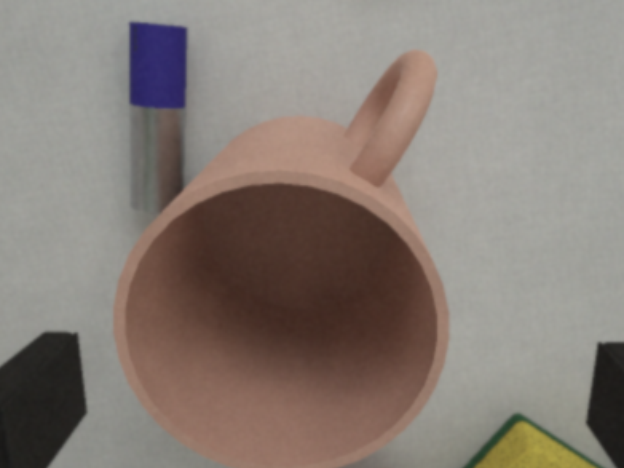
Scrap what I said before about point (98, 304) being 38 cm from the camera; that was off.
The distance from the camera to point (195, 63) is 24 cm.
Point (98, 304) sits 27 cm from the camera.
